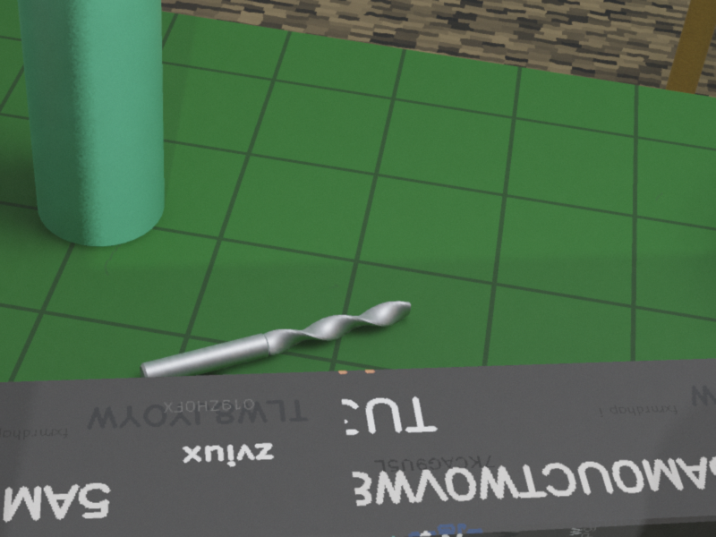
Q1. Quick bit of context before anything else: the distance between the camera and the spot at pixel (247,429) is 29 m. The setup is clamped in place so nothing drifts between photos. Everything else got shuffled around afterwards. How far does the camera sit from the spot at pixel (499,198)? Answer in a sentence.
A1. I'd say 40.3cm.

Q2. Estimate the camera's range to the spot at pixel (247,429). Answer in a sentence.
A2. It looks closer to 28.6cm, so I'd double-check that 29 m.

